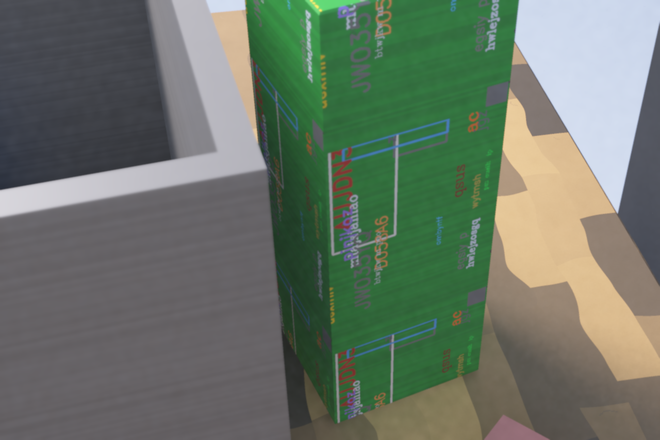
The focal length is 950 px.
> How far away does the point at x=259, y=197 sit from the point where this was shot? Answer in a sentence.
I'd estimate 21.1 cm.
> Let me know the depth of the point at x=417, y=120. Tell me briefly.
Roughly 33.7 cm from the viewpoint.
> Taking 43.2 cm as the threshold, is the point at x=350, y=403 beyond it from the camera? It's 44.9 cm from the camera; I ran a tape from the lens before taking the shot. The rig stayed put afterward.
yes
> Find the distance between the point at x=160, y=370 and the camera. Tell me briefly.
25.4 cm.
